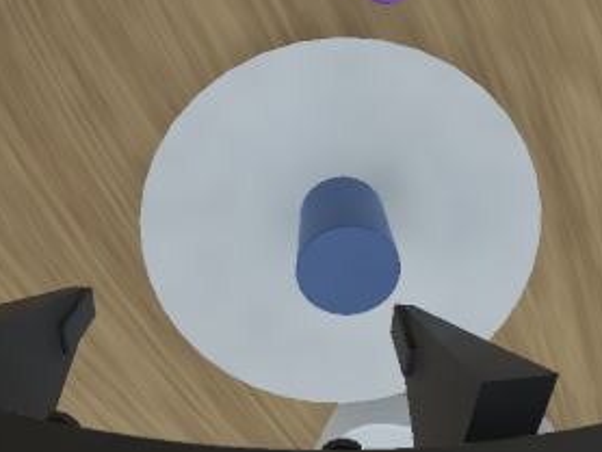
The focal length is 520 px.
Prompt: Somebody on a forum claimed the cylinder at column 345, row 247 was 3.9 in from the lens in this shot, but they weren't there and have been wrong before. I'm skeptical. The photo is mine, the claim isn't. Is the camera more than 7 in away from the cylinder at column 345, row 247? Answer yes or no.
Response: yes

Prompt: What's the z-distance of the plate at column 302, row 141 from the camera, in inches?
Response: 11 in

